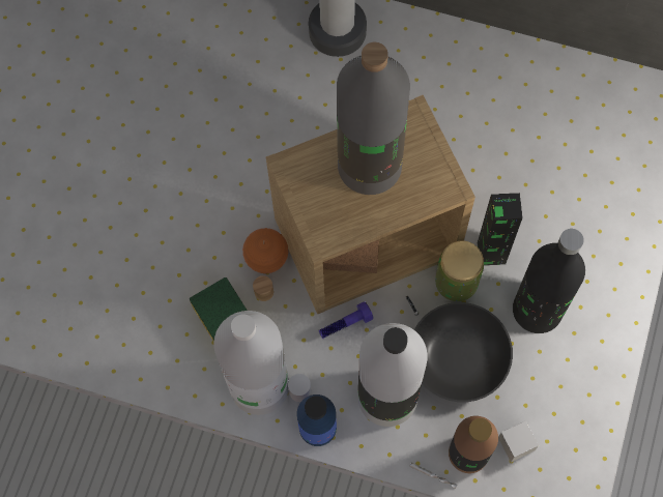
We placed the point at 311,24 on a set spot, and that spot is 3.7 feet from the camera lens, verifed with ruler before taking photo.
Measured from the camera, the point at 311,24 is 3.7 feet away.
